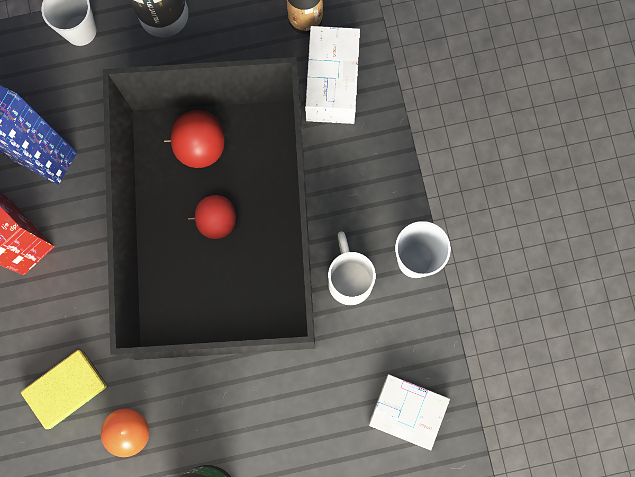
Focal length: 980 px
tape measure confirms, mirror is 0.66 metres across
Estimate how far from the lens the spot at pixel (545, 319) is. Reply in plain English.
Maybe 2.21 metres.
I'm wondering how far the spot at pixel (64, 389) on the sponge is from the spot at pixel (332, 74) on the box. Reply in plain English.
Straight line: 0.59 metres.
